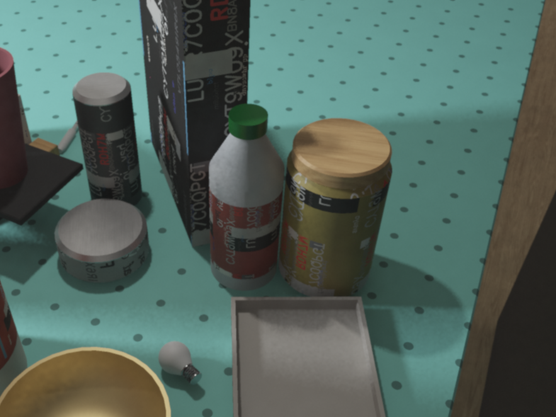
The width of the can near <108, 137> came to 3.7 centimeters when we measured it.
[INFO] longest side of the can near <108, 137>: 8.8 centimeters
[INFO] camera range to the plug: 55.8 centimeters
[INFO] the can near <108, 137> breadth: 3.7 centimeters
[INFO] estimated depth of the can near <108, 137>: 44.9 centimeters
